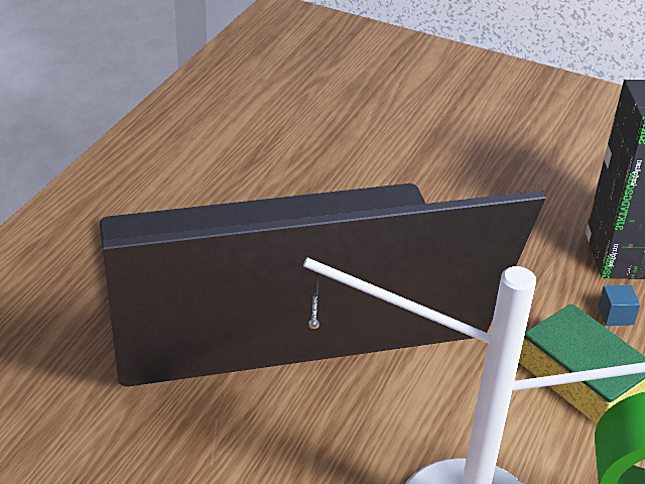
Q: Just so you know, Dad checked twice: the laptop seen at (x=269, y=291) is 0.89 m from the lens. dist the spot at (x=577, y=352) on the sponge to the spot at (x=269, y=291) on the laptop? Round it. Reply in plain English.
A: It comes to 0.29 m.
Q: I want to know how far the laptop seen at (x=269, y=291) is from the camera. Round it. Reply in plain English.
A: Depth: 0.89 m.
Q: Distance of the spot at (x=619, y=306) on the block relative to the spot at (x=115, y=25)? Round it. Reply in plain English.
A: Straight line: 2.03 m.
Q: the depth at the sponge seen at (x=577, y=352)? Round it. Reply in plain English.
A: The camera is 0.97 m from the sponge seen at (x=577, y=352).
